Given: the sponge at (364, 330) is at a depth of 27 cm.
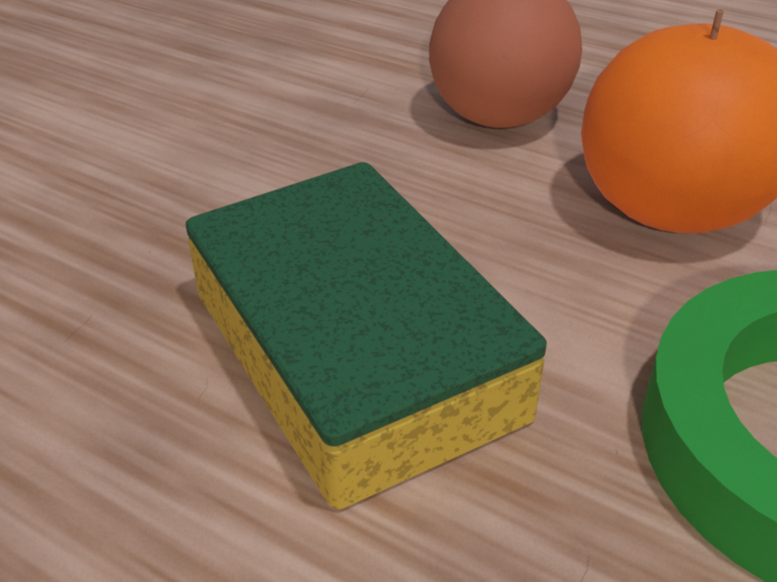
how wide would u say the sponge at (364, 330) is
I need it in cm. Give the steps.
Distance from the camera: about 27.0 cm (from the question)
Opposite edges: (254, 385), (462, 257)
Apparent span = sqrt((462 - 254)^2 + (385 - 257)^2) = 244 px
Focal length: about 920 px
Physical span = distance from the camera * apparent span / focal length = 27.0 * 244 / 920 = 7.2 cm
